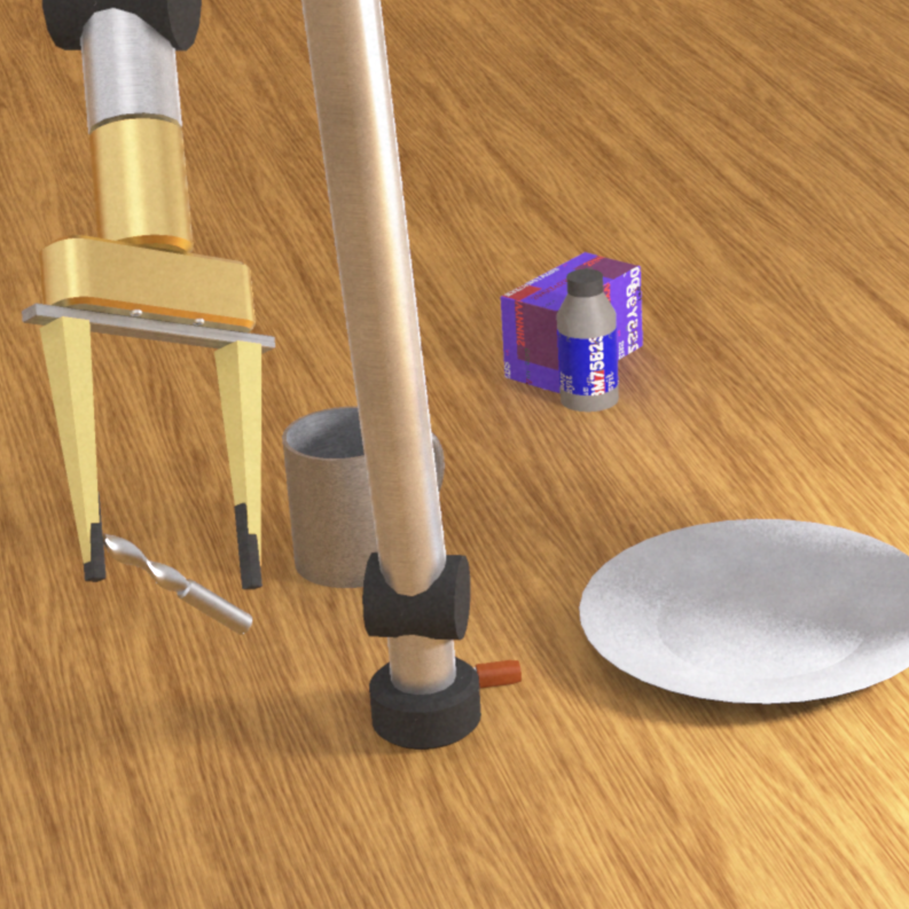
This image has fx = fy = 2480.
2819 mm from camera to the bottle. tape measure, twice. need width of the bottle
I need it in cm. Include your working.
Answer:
Depth = 281.9 cm, as given
Edge pixels: (557, 341), (616, 339)
Size in the image = sqrt((616 - 557)**2 + (341 - 339)**2) = 59 px
Physical size = depth * size in the image / focal length = 281.9 * 59 / 2480 = 6.7 cm
